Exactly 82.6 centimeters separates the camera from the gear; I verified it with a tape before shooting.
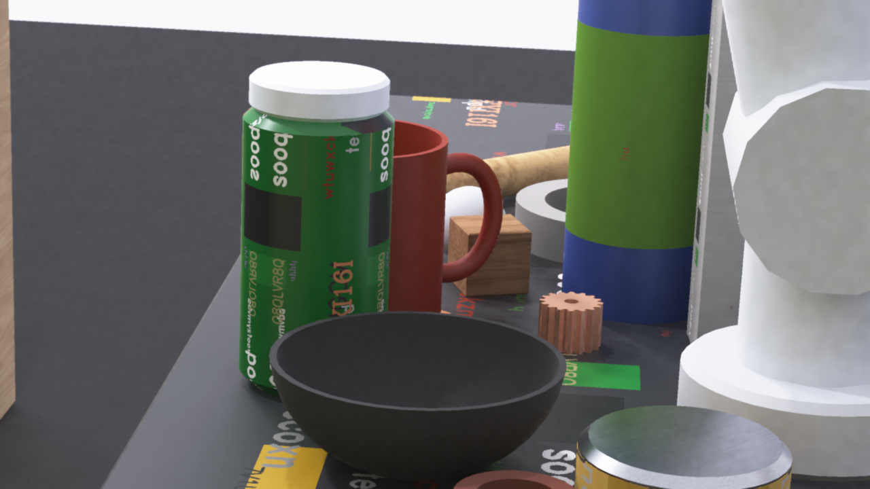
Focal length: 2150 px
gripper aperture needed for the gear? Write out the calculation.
Distance from the camera = 82.6 cm (from the question)
Opposite edges: (538, 321), (600, 324)
Span in the image = sqrt((600 - 538)**2 + (324 - 321)**2) = 62 px
True span = distance from the camera * span in the image / focal length = 82.6 * 62 / 2150 = 2.4 cm
